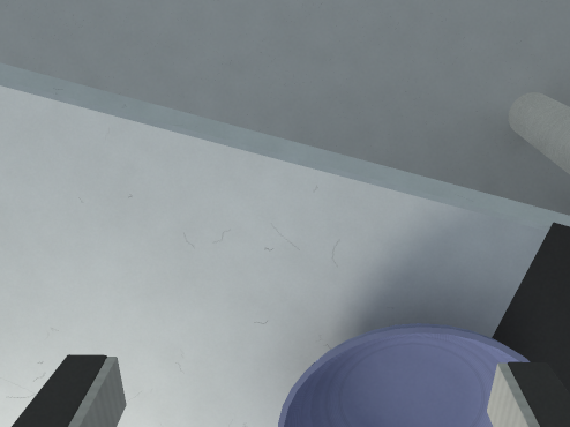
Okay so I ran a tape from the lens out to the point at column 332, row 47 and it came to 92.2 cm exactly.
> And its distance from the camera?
92.2 cm
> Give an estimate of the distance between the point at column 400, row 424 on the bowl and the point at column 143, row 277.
14.2 cm
